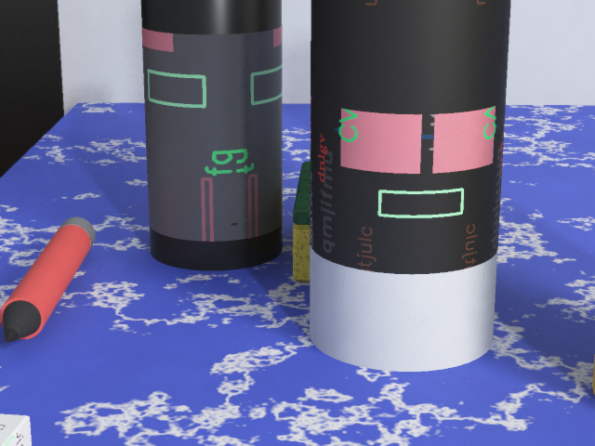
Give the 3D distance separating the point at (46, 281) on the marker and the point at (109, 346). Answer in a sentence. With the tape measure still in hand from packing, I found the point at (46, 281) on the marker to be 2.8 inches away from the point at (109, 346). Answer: It's 2.8 inches.
